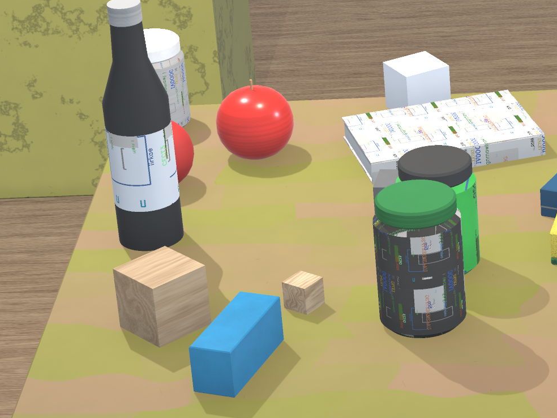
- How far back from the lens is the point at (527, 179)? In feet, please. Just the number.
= 7
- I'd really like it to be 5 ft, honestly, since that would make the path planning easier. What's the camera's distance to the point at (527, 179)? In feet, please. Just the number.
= 7
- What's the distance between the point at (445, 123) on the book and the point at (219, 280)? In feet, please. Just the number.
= 1
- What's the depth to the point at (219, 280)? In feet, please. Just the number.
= 7
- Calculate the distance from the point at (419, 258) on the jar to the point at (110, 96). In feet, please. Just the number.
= 1
